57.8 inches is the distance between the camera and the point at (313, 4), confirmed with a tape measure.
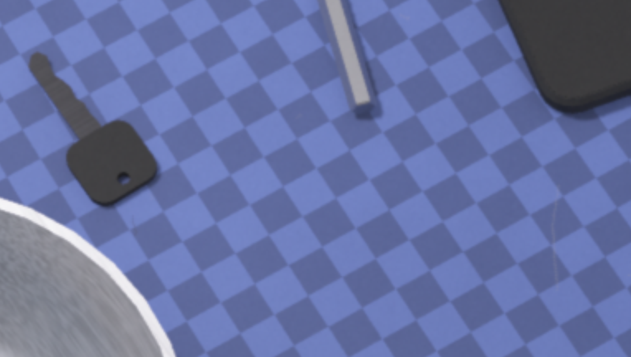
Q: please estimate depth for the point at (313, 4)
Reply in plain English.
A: The point at (313, 4) has a depth from the camera of 57.8 inches.
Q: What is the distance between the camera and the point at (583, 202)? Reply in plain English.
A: The point at (583, 202) sits 56 inches from the camera.
